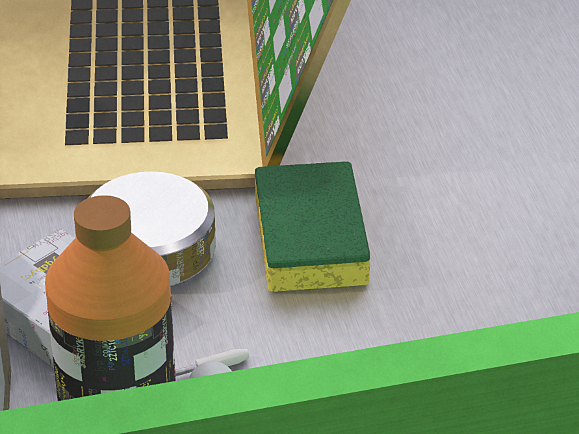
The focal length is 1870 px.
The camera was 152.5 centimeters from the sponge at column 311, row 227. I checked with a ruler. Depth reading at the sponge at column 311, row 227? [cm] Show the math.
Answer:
Depth ≈ 152.5 cm (your figure)
So the depth is 152.5 cm.
